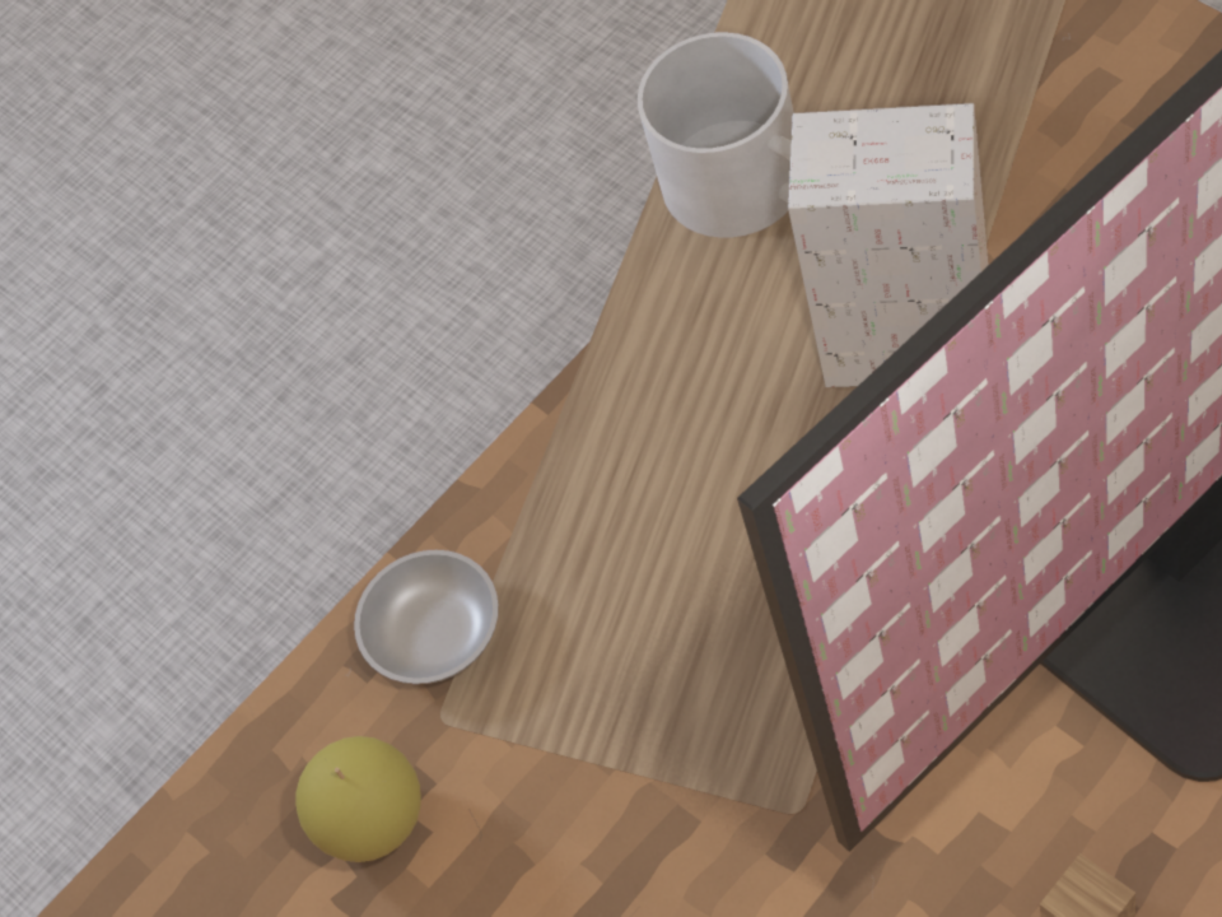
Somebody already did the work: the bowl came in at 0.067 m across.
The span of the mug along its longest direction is 0.101 m.
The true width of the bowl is 0.067 m.
